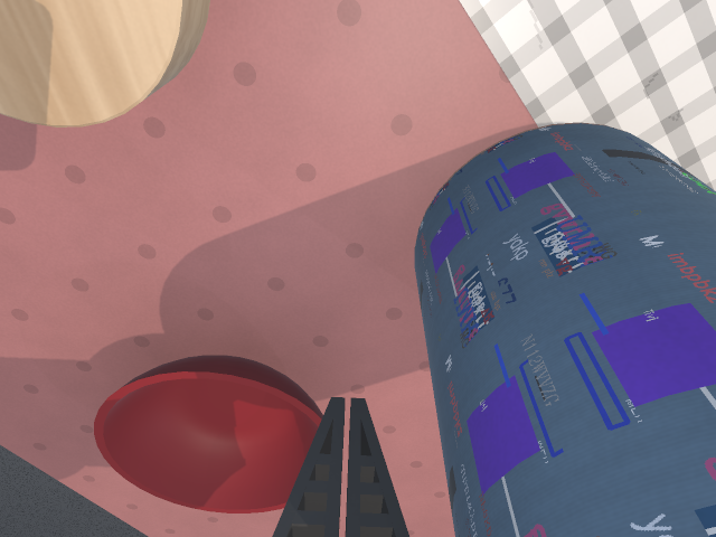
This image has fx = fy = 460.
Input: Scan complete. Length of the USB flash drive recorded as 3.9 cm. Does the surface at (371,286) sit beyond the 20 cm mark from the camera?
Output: no
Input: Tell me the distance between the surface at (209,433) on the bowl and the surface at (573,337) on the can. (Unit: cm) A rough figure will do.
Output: 16 cm
